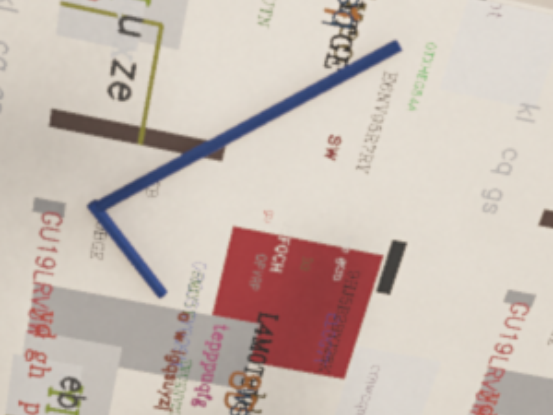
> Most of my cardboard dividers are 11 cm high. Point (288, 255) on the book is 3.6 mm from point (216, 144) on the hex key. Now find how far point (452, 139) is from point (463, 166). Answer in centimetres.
Somewhere around 0.8 cm.
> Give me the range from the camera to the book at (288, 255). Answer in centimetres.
About 24.3 cm.
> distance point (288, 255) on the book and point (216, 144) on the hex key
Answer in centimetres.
3.6 mm can't be right. It looks like about 3.6 cm.
